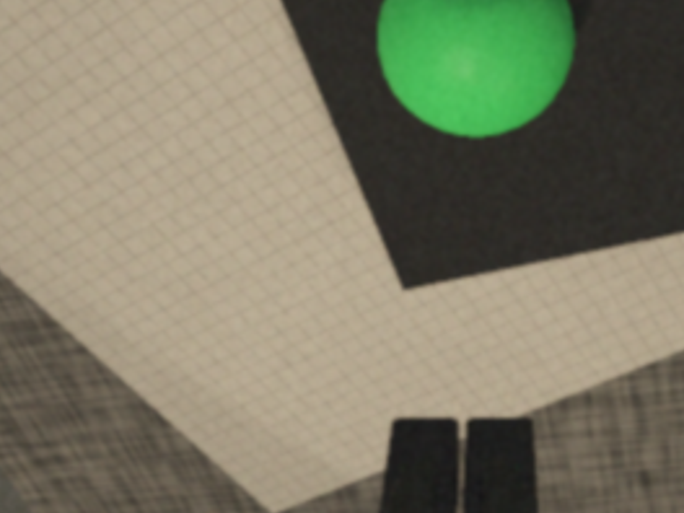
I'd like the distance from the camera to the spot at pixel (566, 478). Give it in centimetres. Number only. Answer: 45.3
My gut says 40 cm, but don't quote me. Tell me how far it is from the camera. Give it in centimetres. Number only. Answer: 45.3
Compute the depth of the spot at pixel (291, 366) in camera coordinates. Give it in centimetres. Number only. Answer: 43.1
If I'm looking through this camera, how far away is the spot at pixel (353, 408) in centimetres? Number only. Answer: 44.2
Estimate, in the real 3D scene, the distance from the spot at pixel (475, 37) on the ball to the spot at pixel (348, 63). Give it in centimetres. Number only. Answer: 7.8
